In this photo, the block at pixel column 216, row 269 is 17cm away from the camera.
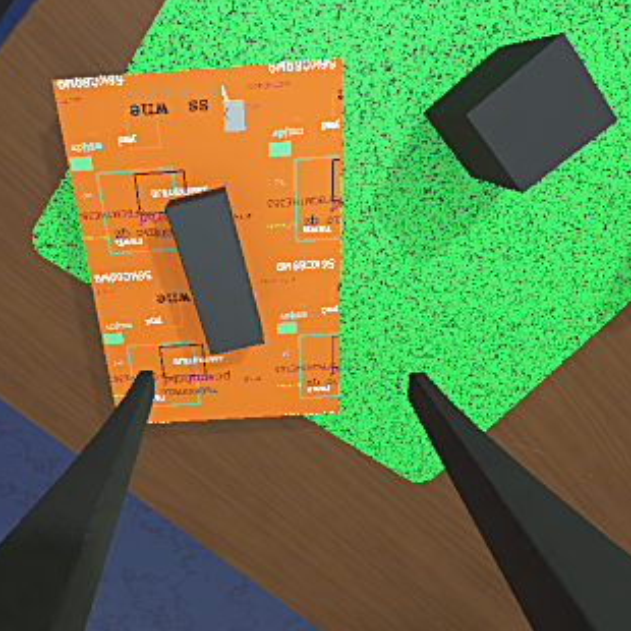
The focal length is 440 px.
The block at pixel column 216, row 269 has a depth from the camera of 17cm.
